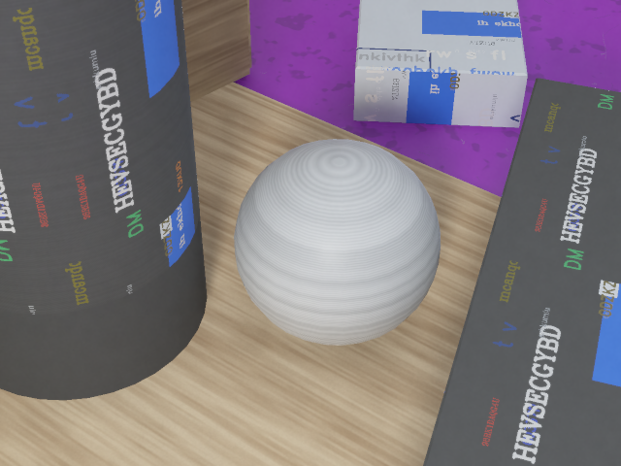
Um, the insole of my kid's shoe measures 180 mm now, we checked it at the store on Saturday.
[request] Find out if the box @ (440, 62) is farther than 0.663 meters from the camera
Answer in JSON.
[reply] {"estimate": false}
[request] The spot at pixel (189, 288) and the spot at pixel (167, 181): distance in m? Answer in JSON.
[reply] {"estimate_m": 0.05}
